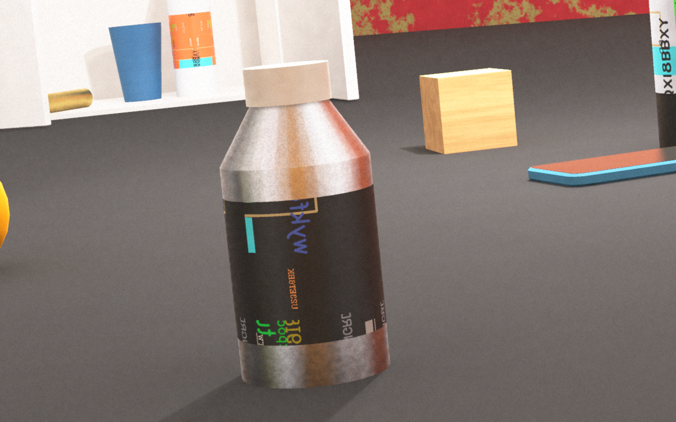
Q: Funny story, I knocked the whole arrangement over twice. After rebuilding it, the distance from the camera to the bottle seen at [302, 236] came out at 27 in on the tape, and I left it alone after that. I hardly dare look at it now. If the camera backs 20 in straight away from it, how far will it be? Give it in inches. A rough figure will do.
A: 47 in
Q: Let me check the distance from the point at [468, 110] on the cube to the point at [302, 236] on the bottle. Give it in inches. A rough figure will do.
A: 36 in
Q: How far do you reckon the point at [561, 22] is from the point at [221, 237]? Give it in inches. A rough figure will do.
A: 160 in
